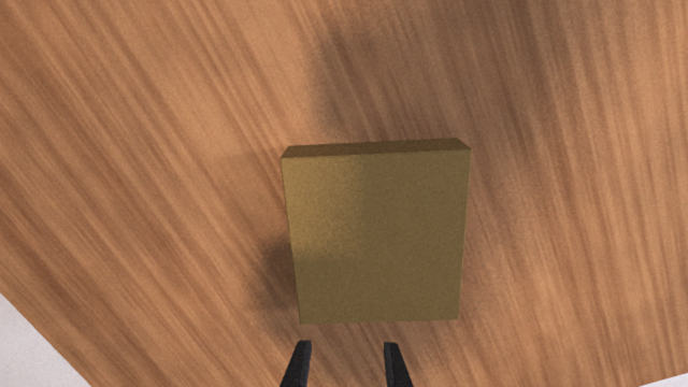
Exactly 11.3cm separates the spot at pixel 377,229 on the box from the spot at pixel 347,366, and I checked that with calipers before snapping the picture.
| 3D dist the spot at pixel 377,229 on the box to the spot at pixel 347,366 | 11.3cm |
